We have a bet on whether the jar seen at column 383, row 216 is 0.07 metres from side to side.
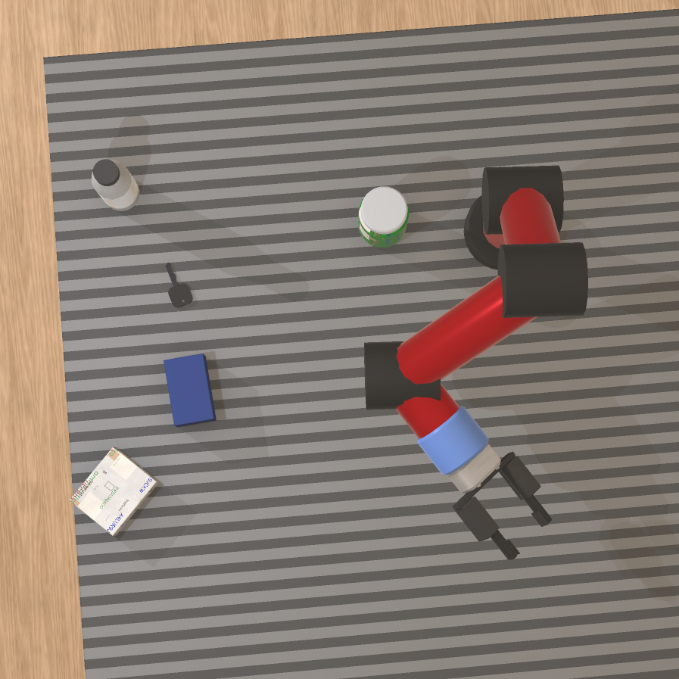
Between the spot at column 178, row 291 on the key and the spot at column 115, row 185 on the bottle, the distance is 0.16 metres.
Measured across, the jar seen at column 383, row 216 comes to 0.06 metres.
